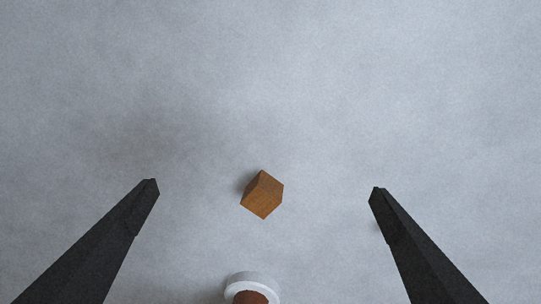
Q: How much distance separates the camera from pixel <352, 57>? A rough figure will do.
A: 21 centimetres.
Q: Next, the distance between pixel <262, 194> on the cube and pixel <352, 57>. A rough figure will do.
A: 16 centimetres.
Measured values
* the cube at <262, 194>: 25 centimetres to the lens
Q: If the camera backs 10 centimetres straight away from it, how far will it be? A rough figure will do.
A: 35 centimetres.
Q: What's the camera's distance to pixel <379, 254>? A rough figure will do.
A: 31 centimetres.
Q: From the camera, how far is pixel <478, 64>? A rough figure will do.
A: 20 centimetres.
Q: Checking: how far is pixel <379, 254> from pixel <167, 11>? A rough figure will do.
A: 37 centimetres.
